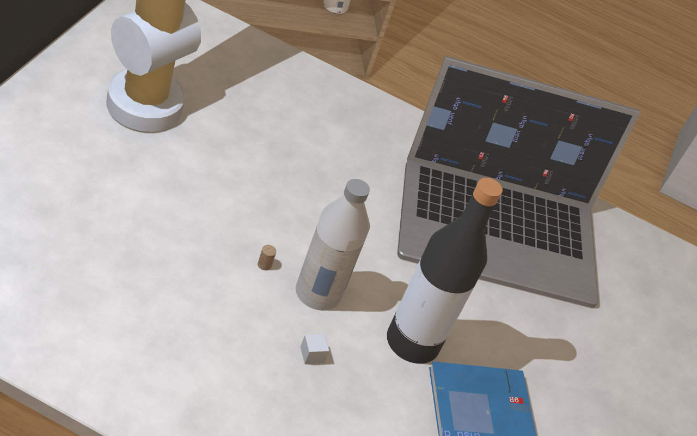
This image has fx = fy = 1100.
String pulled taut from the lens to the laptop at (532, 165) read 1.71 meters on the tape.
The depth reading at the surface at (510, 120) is 1.66 meters.
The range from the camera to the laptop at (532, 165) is 1.71 meters.
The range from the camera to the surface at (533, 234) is 1.68 meters.
